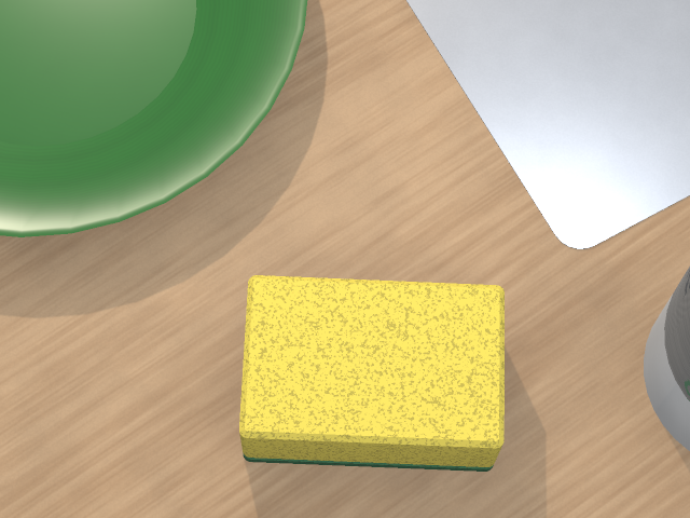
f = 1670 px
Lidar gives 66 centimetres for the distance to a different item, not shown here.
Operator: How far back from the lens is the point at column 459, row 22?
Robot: About 67.7 centimetres.
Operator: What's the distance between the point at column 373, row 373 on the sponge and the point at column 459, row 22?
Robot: Close to 16.9 centimetres.
